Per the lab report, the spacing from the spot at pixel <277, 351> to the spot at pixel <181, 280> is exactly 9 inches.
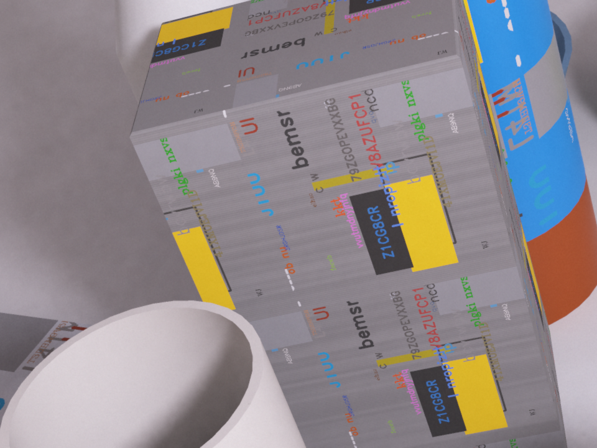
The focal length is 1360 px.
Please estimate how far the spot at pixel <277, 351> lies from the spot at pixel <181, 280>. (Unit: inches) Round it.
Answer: 9 inches
